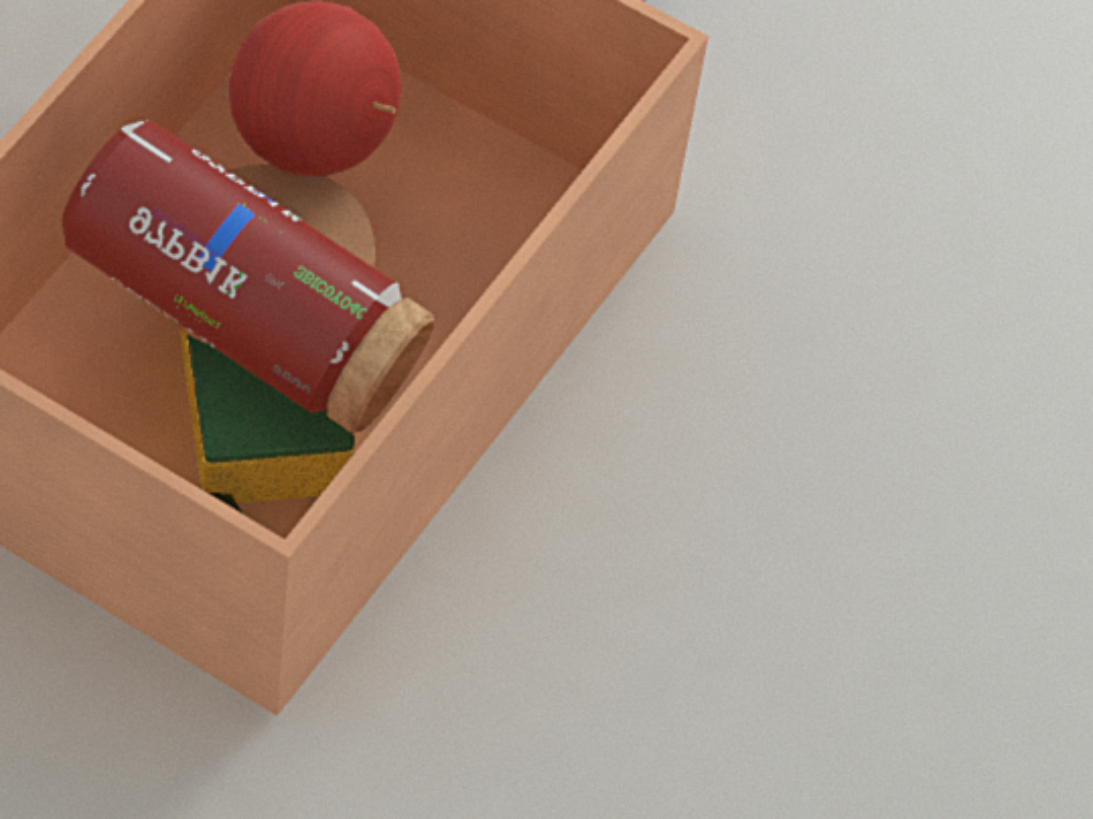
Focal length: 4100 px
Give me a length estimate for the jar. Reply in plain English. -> The overall length of the jar works out to 0.15 m.
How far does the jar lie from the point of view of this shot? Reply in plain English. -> In camera coordinates, the jar has a depth of 1.59 m.
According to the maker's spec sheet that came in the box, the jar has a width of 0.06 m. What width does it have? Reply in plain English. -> Width-wise, the jar comes in at 0.06 m.
